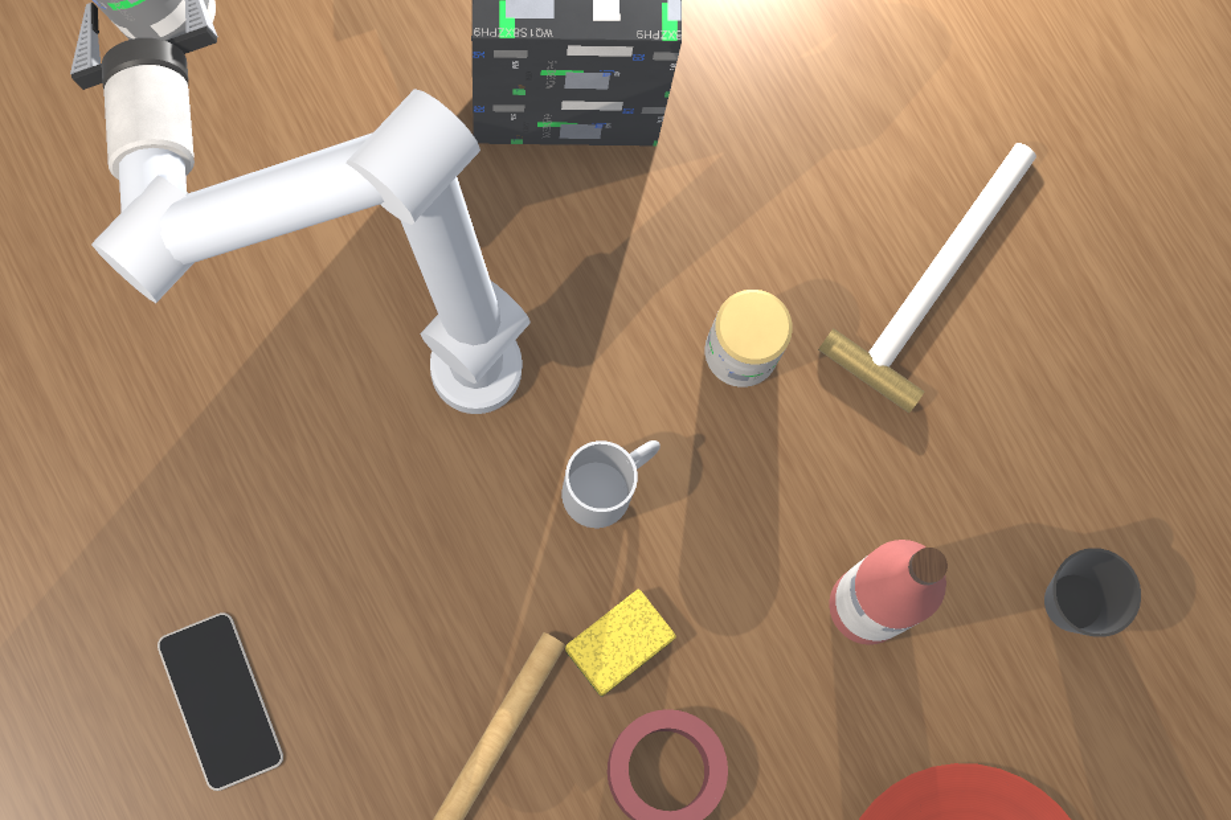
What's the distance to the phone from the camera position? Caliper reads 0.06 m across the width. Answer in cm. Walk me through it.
Real span = 6.0 cm, as given
Endpoints: (183, 715), (257, 687)
Span in pixels = √((257 − 183)² + (715 − 687)²) = 79 px
Focal length ≈ 2130 px
Distance = focal length × real span ÷ span in pixels = 2130 × 6.0 ÷ 79 = 161.8 cm
